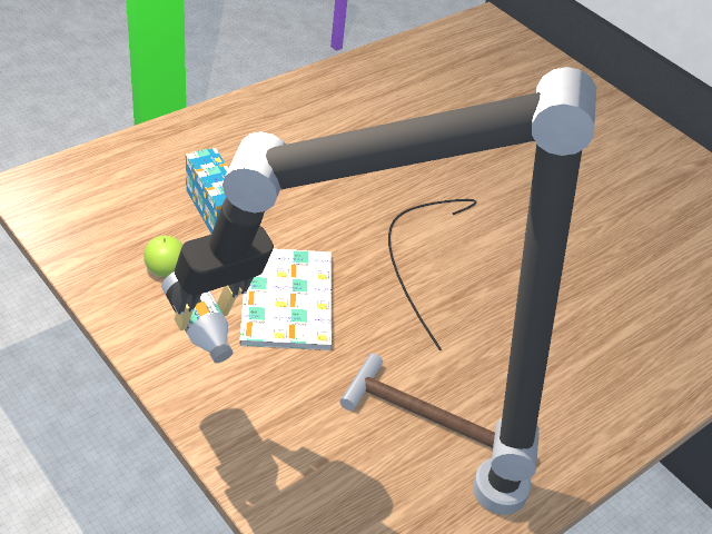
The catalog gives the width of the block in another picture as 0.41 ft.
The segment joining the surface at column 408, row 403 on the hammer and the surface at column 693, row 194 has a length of 2.9 ft.
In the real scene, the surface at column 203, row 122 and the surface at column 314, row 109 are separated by 0.8 ft, point to point.
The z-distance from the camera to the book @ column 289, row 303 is 5.8 ft.
